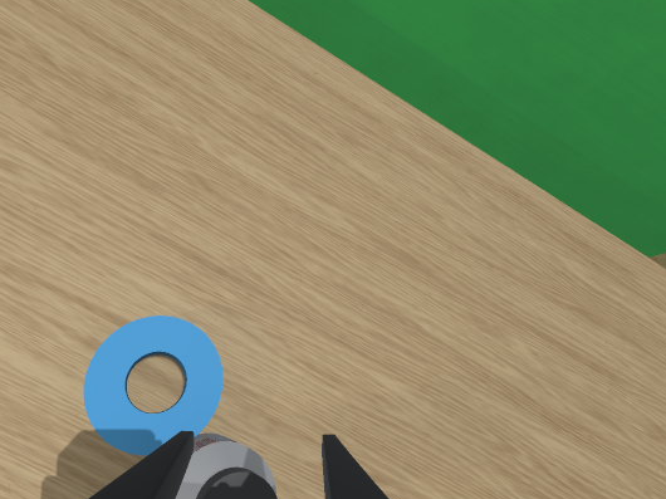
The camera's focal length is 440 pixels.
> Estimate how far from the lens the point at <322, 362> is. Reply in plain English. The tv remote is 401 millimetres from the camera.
Approximately 295 millimetres.
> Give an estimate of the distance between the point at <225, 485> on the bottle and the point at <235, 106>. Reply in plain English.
approx 262 millimetres
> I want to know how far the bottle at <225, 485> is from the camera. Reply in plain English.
About 158 millimetres.
